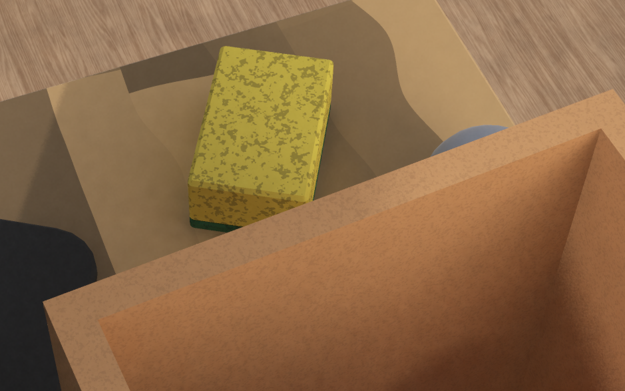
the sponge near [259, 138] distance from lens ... 71.3 cm
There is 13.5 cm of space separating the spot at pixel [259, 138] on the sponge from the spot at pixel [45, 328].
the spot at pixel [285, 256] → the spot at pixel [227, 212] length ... 25.3 cm
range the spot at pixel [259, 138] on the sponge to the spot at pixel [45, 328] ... 13.5 cm
